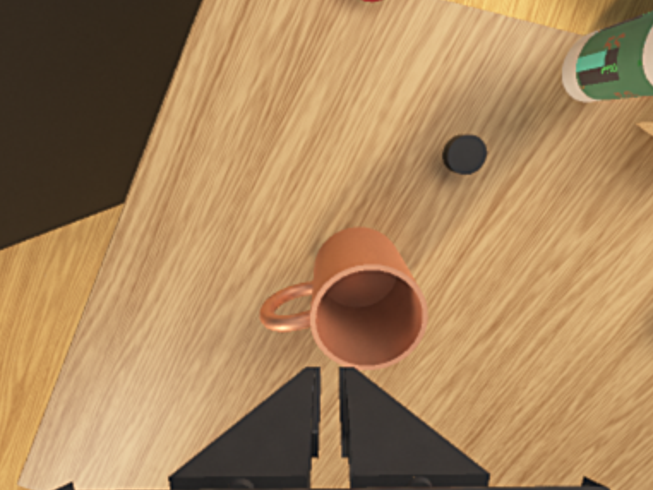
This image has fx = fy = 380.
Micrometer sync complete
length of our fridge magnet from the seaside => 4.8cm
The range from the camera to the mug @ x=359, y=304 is 30.3cm.
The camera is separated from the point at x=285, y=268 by 29.9cm.
